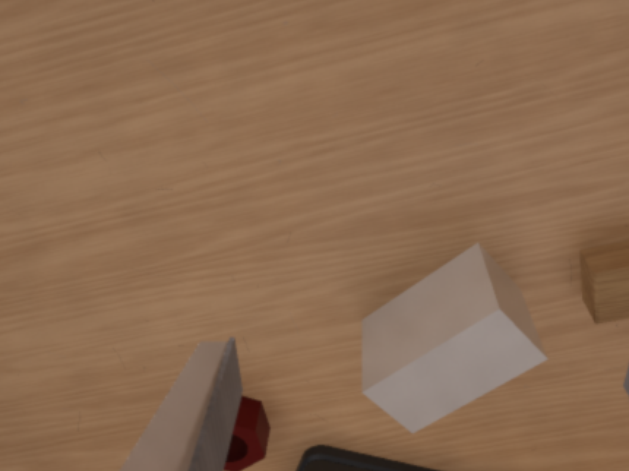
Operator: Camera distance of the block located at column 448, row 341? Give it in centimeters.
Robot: 18.4
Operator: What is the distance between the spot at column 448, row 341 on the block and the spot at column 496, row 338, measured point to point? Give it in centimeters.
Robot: 1.6
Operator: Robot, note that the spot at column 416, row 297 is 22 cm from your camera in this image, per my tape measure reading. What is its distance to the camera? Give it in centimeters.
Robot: 22
